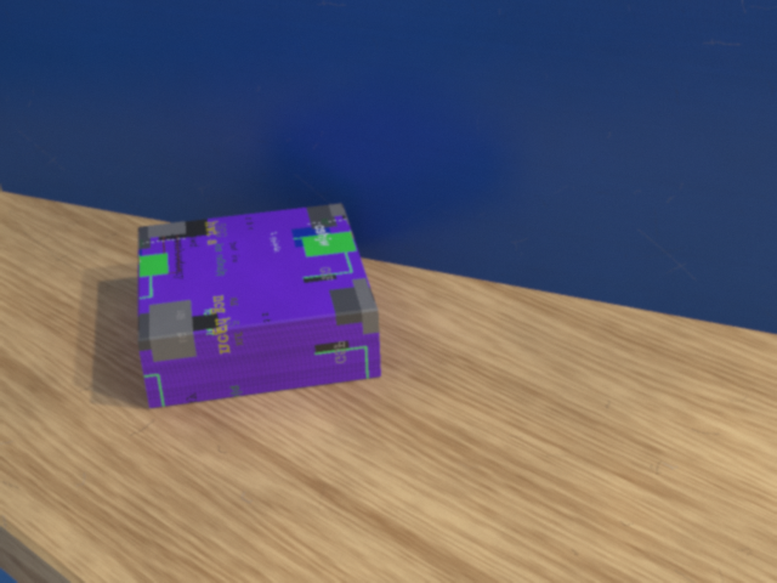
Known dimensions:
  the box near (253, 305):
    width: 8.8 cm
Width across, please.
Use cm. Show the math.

Physical size = 8.8 cm, as given
There's nothing to calculate: the width is 8.8 cm.
